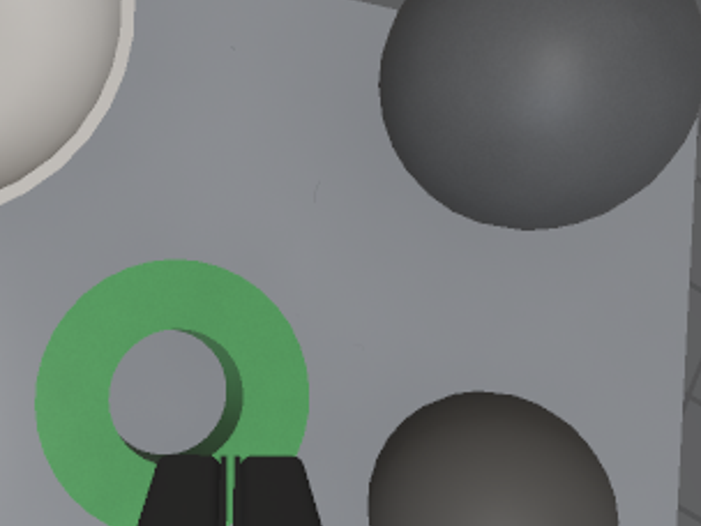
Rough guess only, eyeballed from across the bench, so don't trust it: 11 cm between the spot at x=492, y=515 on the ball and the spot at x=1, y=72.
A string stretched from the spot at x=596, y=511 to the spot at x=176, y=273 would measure 11 cm.
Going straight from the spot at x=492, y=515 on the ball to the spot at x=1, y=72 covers 15 cm.
